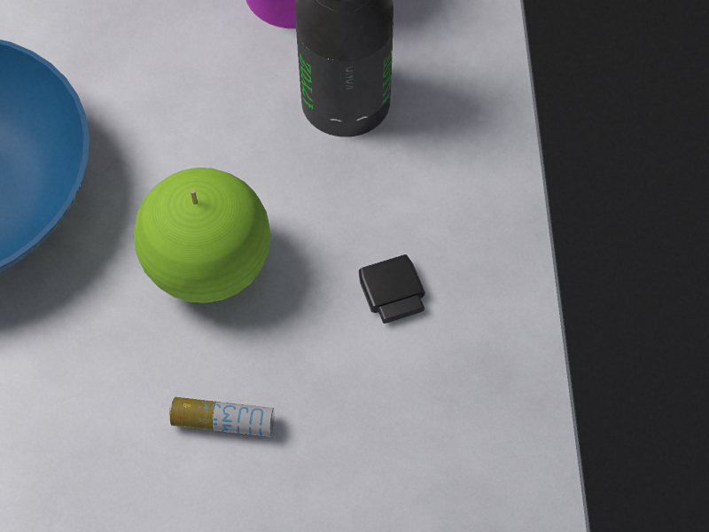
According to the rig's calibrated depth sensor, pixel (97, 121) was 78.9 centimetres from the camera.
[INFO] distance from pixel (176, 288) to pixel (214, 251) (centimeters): 3.4
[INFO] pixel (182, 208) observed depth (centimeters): 67.3
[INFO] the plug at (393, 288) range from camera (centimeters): 71.9
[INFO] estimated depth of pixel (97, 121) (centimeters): 78.9
